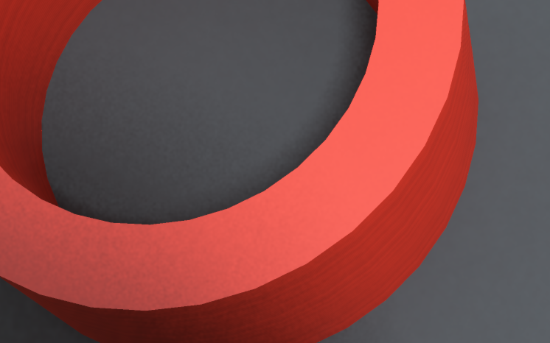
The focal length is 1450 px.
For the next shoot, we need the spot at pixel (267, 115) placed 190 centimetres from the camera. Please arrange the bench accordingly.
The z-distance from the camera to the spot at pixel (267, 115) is 29.5 centimetres.
